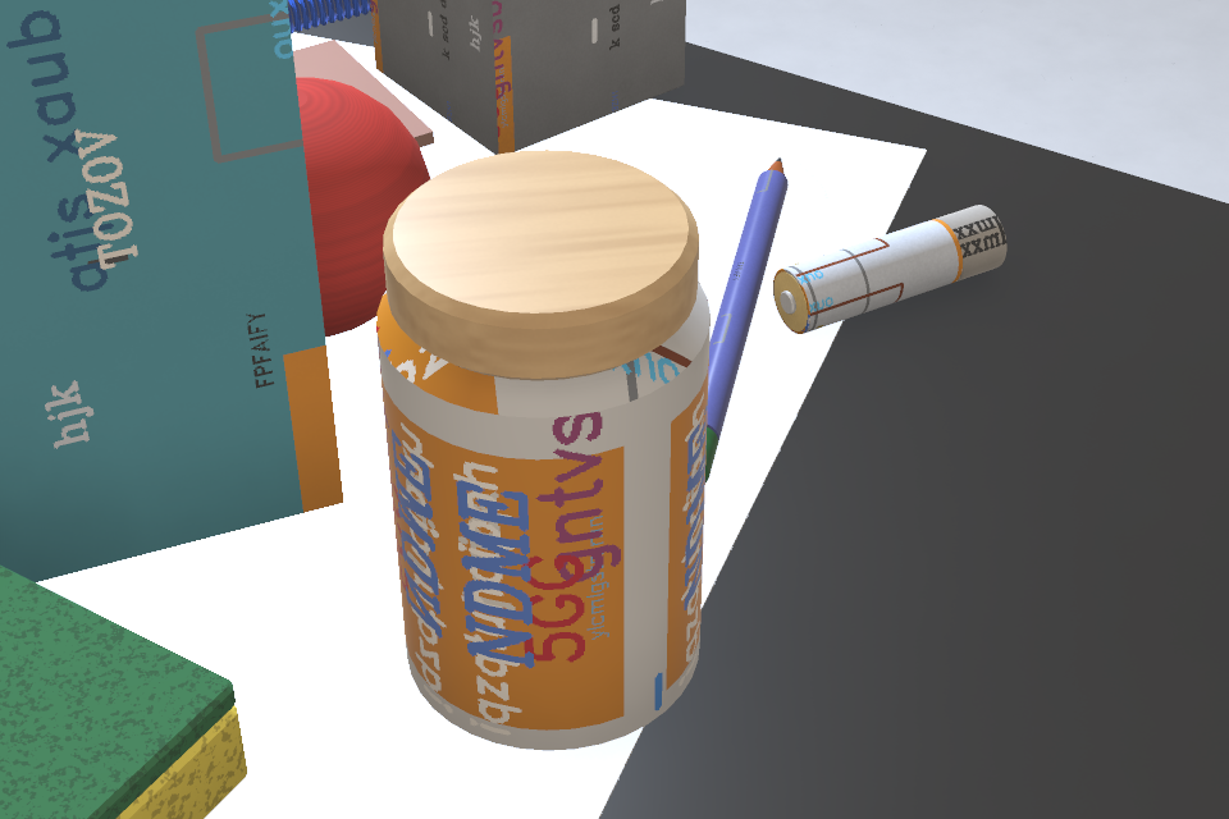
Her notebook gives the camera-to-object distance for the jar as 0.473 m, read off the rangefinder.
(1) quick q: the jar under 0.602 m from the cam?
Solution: Yes.
